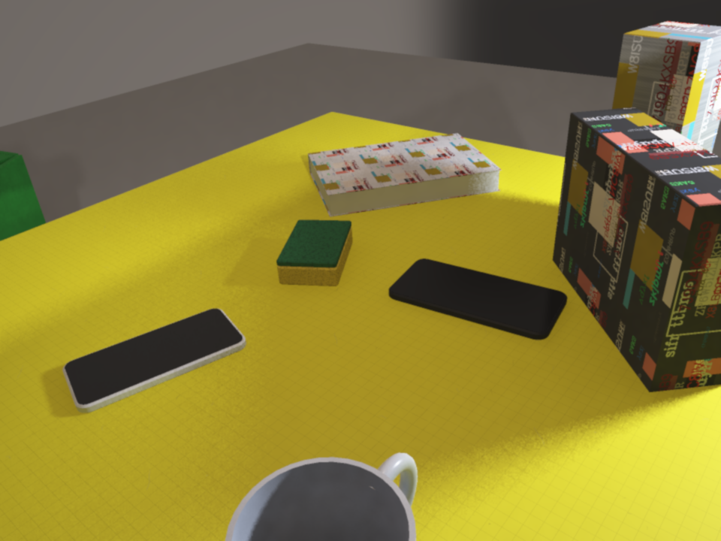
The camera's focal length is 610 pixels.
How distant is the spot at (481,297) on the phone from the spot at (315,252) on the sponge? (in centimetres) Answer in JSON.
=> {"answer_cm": 17}
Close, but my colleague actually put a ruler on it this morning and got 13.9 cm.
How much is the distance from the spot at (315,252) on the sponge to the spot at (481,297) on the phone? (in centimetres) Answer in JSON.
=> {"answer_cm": 13.9}
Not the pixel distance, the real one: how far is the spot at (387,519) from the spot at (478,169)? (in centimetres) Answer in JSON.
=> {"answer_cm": 44.5}
